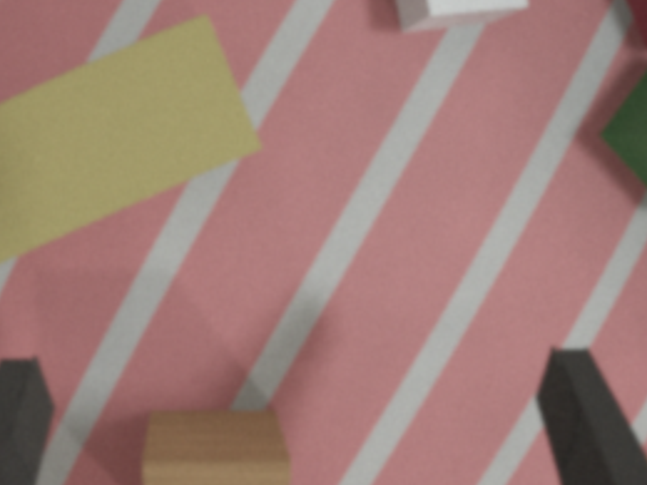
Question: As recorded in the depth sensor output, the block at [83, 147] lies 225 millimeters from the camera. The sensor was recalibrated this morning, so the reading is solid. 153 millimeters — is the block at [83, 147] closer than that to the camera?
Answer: no

